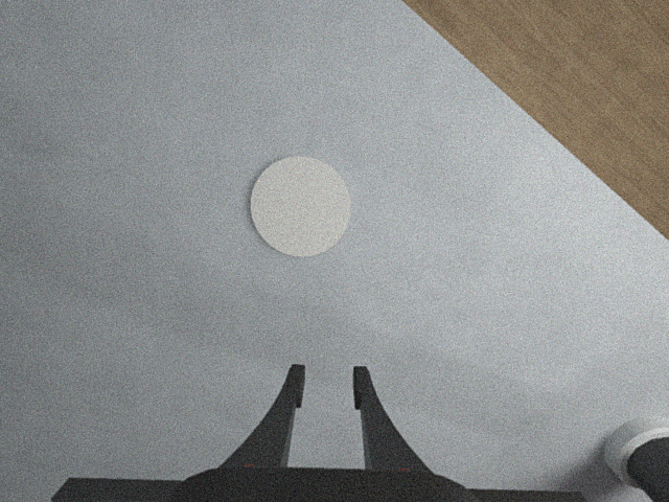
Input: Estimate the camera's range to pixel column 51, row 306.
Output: 34.9 cm
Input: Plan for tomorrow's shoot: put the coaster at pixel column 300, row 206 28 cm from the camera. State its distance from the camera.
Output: 30.8 cm
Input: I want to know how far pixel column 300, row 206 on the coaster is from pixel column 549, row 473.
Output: 44.3 cm
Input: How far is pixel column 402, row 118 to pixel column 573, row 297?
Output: 25.3 cm
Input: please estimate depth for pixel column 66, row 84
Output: 28.7 cm
